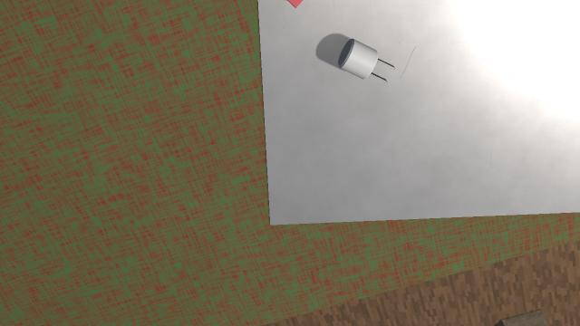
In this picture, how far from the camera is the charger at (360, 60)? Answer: ~0.441 metres
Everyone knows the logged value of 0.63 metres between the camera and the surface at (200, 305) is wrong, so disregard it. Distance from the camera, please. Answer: ~0.585 metres
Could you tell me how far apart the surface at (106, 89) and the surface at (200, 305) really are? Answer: ~0.247 metres
